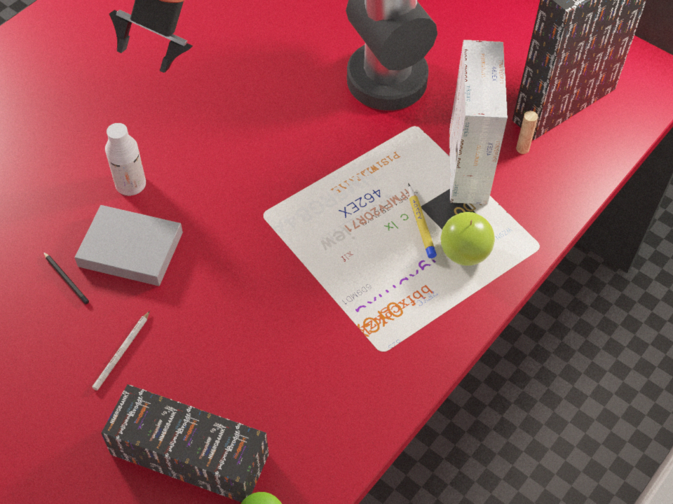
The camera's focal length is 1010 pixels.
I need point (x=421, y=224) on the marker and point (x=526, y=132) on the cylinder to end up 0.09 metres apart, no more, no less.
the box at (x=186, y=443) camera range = 1.29 metres.
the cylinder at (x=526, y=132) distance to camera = 1.61 metres.
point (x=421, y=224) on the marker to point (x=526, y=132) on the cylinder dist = 0.23 metres.
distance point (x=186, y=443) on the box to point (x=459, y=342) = 0.42 metres.
